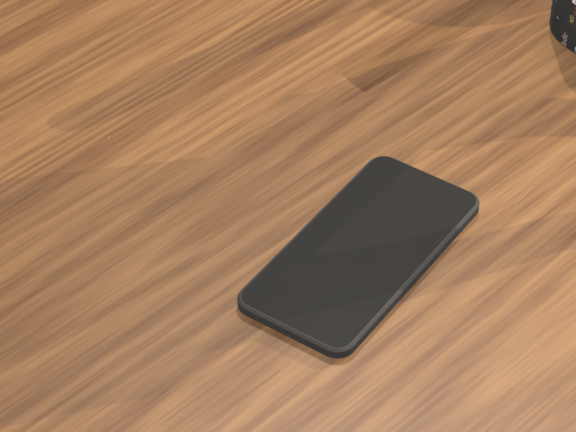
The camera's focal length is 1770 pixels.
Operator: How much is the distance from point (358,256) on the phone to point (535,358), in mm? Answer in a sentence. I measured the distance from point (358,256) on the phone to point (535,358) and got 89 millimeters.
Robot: The direct distance between point (358,256) on the phone and point (535,358) works out to 89 millimeters.
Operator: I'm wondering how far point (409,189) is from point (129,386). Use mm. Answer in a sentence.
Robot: In the real scene, point (129,386) and point (409,189) are separated by 163 millimeters, point to point.
